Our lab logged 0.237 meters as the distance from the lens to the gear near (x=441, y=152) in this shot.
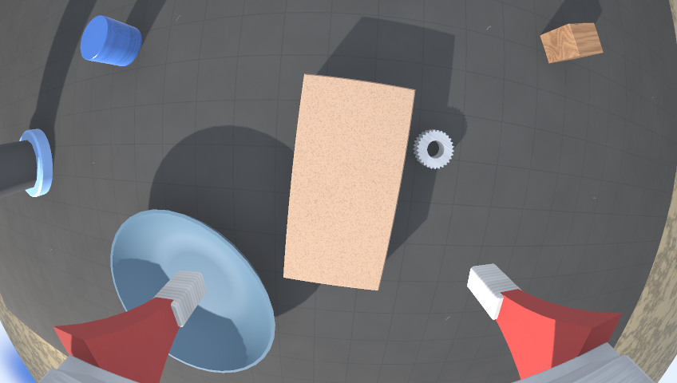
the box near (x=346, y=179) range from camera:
0.217 meters
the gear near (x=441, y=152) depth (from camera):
0.237 meters
